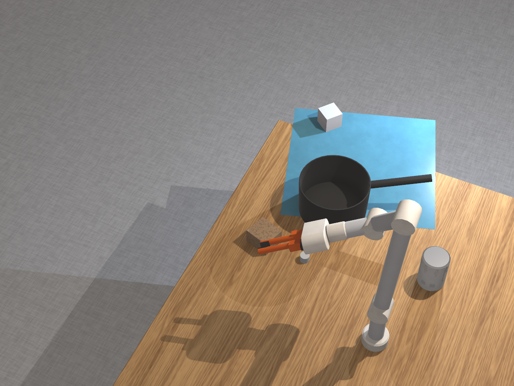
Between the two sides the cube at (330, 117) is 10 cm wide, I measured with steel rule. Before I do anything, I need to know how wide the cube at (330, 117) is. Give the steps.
Physical size ≈ 10.0 cm (your figure)
No estimate is needed, so the answer is 10.0 cm.
